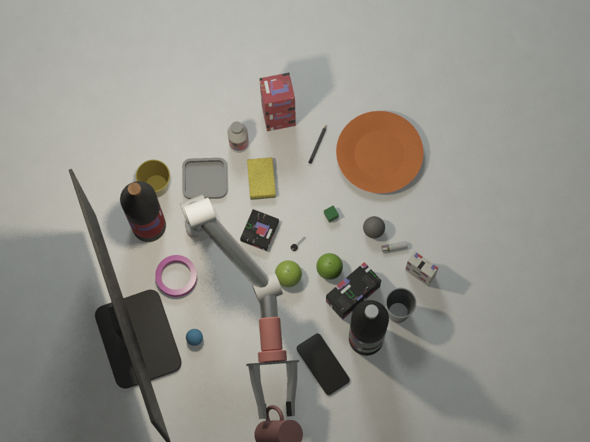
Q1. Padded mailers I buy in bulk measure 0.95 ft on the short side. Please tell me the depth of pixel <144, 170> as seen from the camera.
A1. 11.5 ft

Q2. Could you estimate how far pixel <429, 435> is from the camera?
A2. 11 ft

